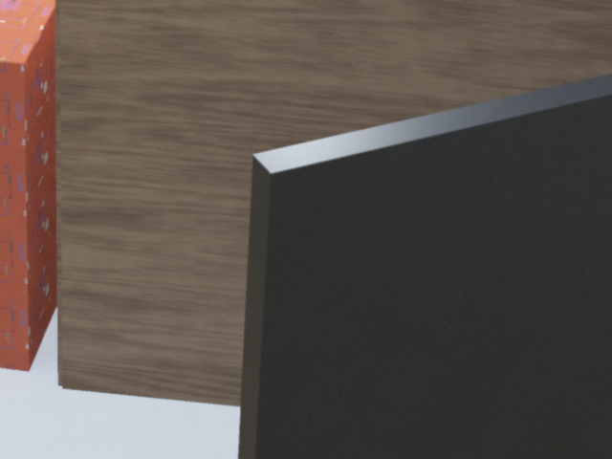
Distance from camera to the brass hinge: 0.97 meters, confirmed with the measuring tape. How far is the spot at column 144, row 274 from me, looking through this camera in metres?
1.71
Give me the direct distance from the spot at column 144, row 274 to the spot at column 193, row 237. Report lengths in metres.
0.06
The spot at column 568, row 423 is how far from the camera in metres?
1.3
